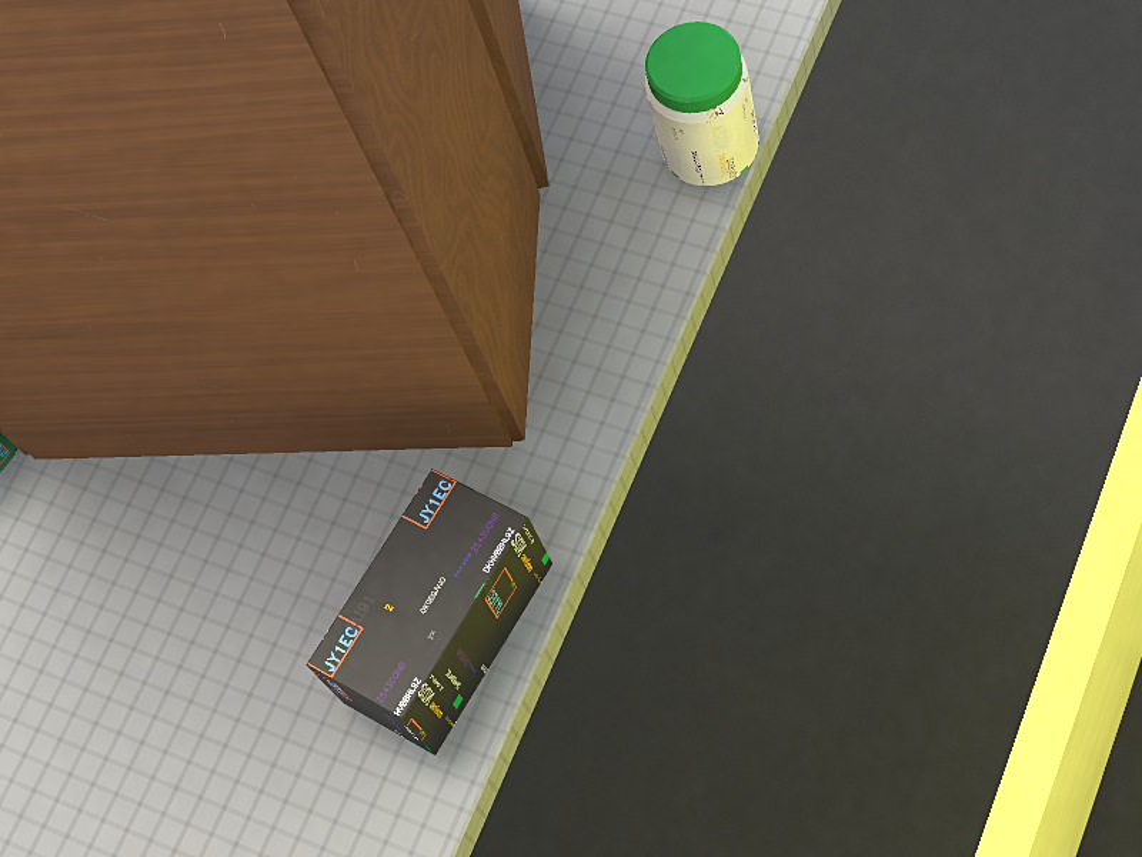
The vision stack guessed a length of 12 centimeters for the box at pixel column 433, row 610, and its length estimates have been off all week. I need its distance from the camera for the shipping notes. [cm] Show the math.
Actual span ≈ 13.6 cm
Edges: (367, 716), (497, 503)
Apparent span = sqrt((497 - 367)^2 + (716 - 503)^2) = 250 px
Focal length ≈ 1980 px
Depth = focal length * actual span / apparent span = 1980 * 13.6 / 250 = 107.7 cm
